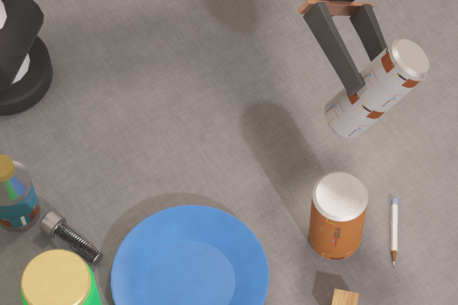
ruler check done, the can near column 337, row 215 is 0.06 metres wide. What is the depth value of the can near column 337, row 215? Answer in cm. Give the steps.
Physical size = 6.0 cm (from the question)
Edges: (310, 212), (364, 218)
Size in the image = sqrt((364 - 310)**2 + (218 - 212)**2) = 54 px
Focal length ~ 1230 px
Depth = focal length * physical size / size in the image = 1230 * 6.0 / 54 = 136.7 cm
